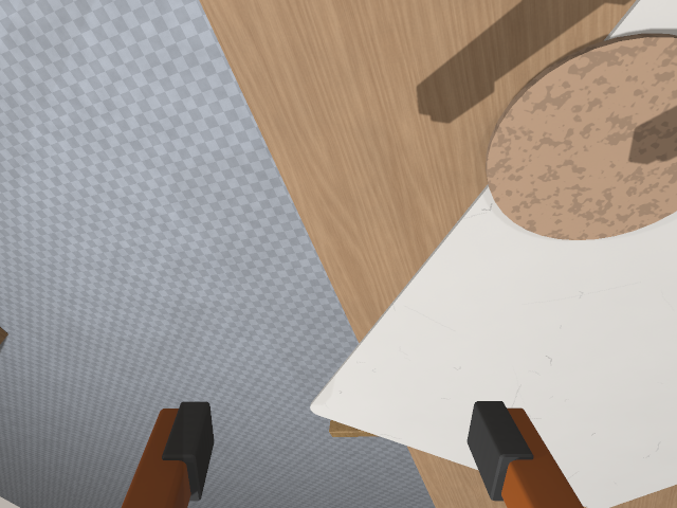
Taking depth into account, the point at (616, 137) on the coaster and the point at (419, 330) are 140 mm apart.
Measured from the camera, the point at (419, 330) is 269 mm away.
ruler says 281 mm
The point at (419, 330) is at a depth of 281 mm.
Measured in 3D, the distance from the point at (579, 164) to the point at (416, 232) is 76 mm.
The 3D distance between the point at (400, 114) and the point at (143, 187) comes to 1390 mm.
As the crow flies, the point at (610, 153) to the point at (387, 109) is 90 mm.
